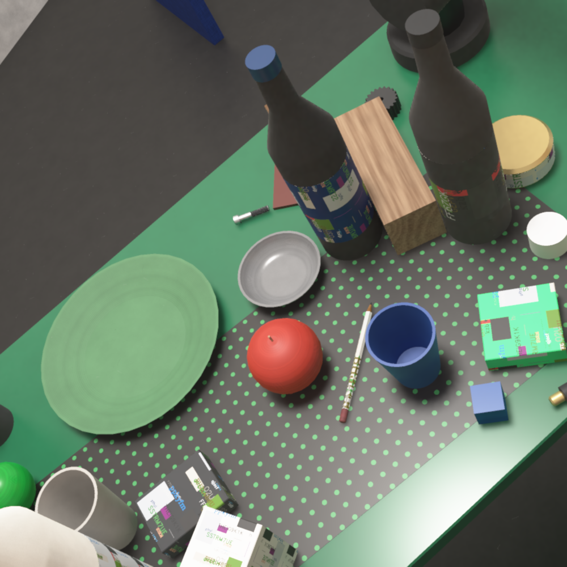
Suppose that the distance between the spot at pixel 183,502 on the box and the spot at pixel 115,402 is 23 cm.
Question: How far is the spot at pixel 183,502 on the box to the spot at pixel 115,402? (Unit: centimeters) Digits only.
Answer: 23

